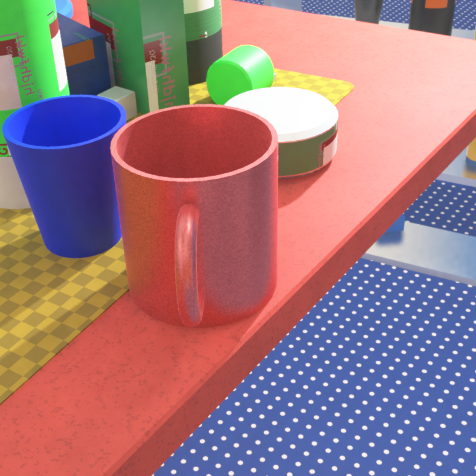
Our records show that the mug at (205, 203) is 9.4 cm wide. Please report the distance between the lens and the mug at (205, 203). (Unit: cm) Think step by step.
Actual span = 9.4 cm (given)
Endpoints: (119, 215), (277, 215)
Span in the image = 277 - 119 = 158 px
Focal length ~ 760 px
Depth = focal length * actual span / span in the image = 760 * 9.4 / 158 = 45.2 cm
